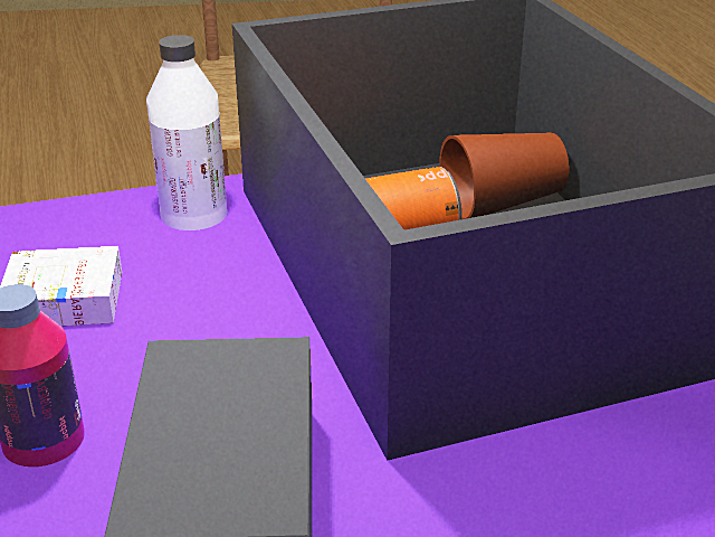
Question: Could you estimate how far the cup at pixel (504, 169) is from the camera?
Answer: Roughly 90.8 centimetres.

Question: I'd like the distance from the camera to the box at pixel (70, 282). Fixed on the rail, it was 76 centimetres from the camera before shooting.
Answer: The camera is 76 centimetres from the box at pixel (70, 282).

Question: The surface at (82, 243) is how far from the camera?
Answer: It's 85.6 centimetres away.

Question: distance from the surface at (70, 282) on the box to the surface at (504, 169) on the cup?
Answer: Straight line: 35.6 centimetres.

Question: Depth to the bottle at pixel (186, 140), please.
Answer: The camera is 82.8 centimetres from the bottle at pixel (186, 140).

